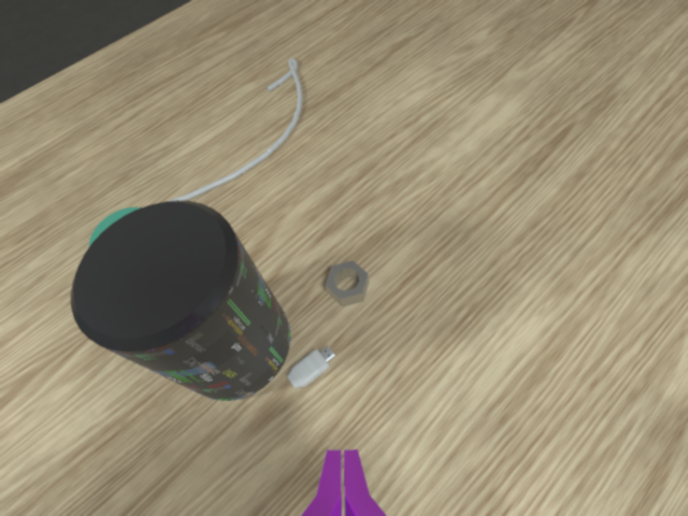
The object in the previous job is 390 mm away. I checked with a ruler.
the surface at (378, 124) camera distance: 353 mm
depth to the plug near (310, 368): 243 mm
